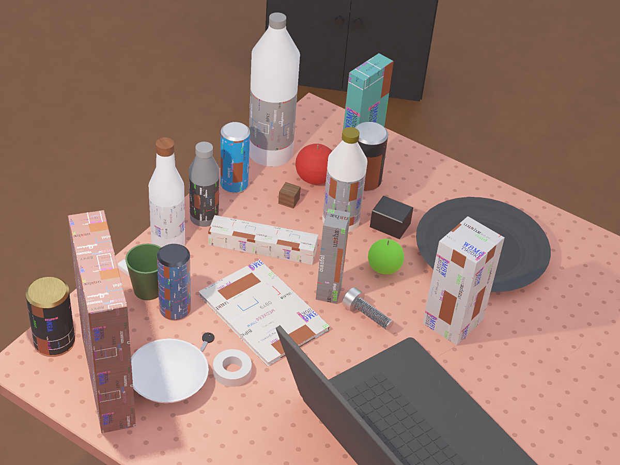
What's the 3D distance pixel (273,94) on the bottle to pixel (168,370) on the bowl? approximately 0.56 meters
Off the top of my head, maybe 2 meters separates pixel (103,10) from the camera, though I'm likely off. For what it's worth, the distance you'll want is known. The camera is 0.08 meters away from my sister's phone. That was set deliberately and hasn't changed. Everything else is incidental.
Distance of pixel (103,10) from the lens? approximately 4.01 meters
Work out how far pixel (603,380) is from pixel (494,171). approximately 1.73 meters
